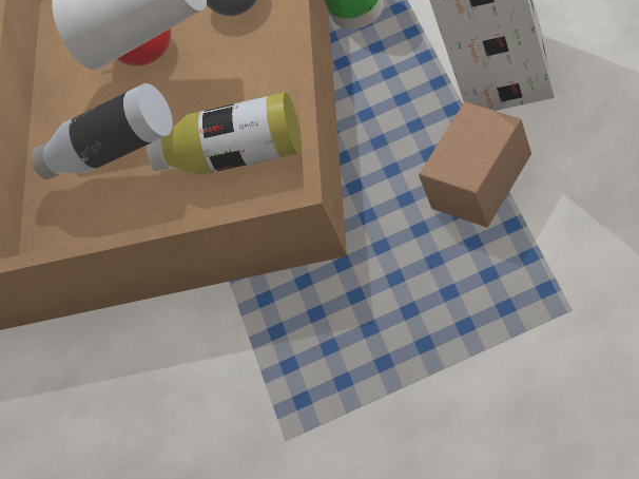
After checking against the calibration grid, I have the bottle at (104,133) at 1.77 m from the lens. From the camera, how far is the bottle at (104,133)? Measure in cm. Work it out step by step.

Depth = 177.0 cm (your figure)
There's nothing to calculate: the depth is 177.0 cm.
